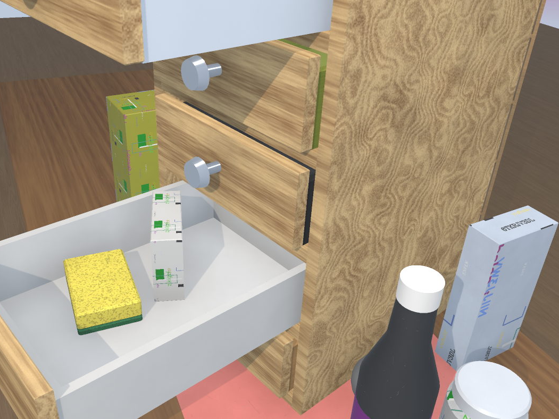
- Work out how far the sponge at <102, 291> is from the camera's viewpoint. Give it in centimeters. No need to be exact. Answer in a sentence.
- The camera depth at the sponge at <102, 291> is 51 cm.
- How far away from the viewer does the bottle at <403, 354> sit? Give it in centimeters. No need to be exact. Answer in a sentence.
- Relative to the camera, the bottle at <403, 354> sits at a depth of 40 cm.
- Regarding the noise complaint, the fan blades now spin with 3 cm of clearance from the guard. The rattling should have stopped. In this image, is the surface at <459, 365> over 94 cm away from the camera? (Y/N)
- N
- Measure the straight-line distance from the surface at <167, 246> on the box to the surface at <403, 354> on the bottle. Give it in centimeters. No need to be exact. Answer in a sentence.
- In the real scene, the surface at <167, 246> on the box and the surface at <403, 354> on the bottle are separated by 23 cm, point to point.
